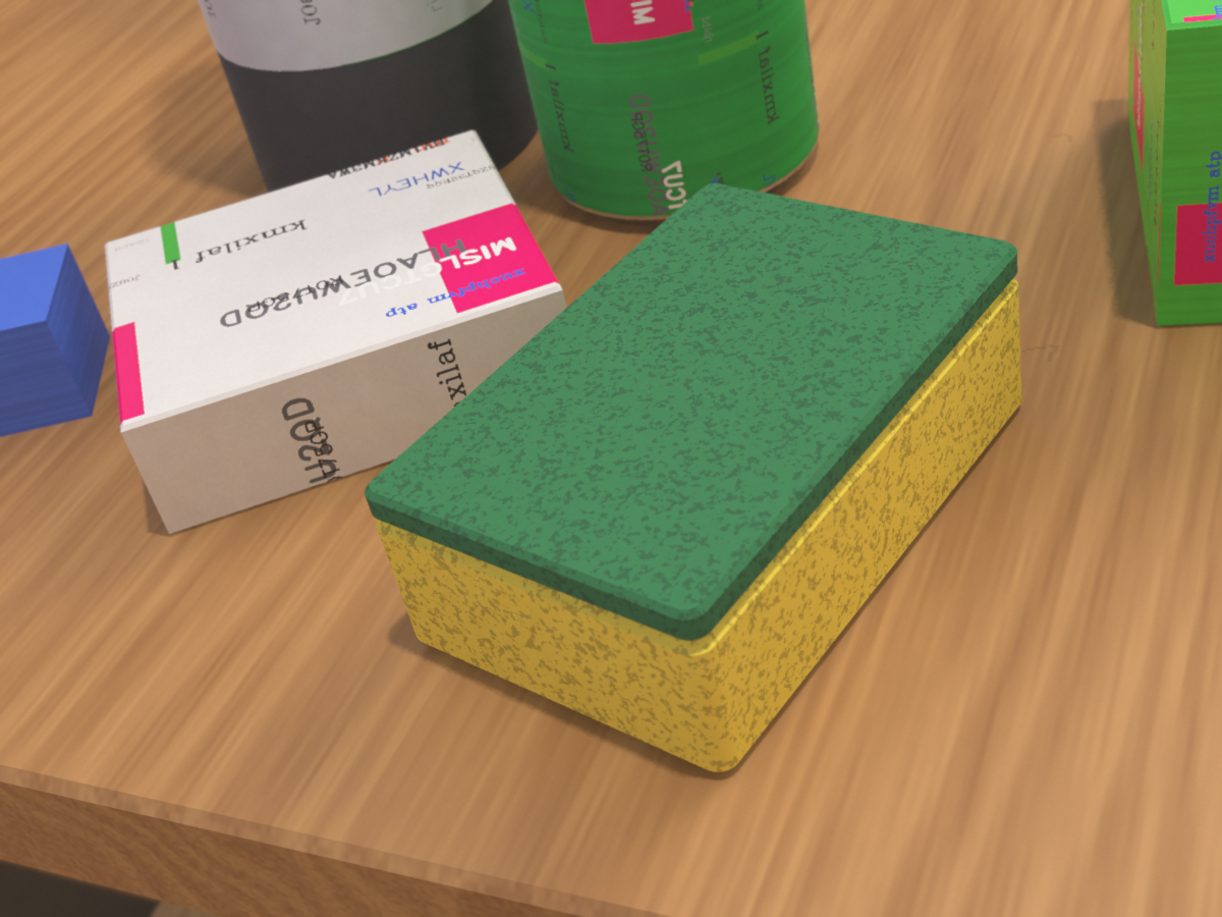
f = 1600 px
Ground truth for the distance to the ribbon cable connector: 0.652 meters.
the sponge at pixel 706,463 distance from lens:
0.244 meters
